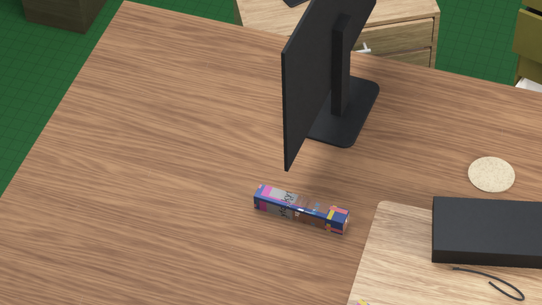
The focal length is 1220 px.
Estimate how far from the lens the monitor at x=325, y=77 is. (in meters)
2.7 metres
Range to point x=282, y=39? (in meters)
3.02 metres
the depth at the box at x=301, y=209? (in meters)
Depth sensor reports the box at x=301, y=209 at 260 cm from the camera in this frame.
2.6 metres
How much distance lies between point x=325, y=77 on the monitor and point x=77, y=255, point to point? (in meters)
0.66 metres
